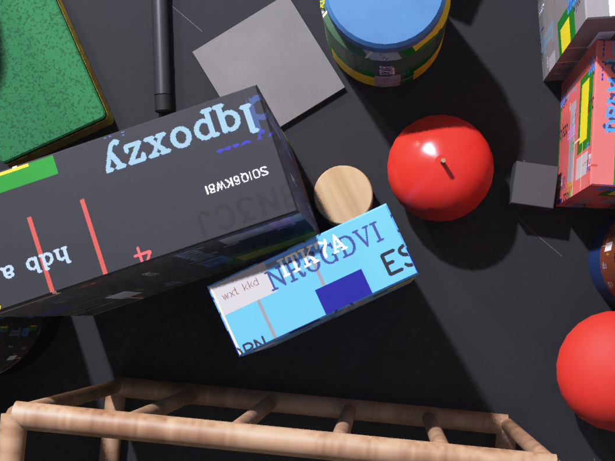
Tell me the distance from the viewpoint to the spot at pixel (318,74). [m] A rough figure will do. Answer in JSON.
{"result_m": 0.75}
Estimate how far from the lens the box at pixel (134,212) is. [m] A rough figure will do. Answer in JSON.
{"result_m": 0.55}
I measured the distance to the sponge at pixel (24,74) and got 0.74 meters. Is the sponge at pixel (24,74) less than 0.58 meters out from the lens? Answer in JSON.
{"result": false}
